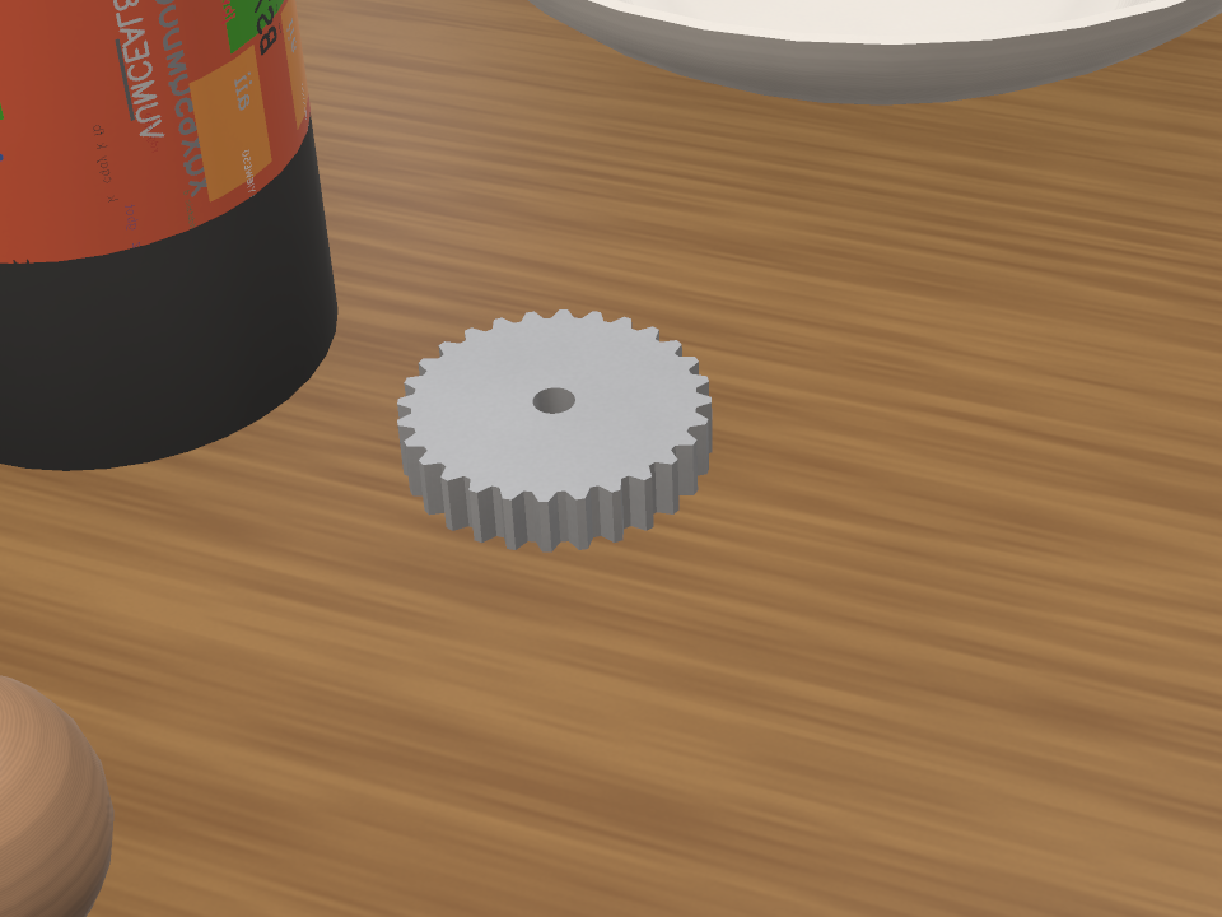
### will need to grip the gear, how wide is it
That'd be about 4.8 centimetres.

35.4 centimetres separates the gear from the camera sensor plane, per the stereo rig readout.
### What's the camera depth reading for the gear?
It's 35.4 centimetres.

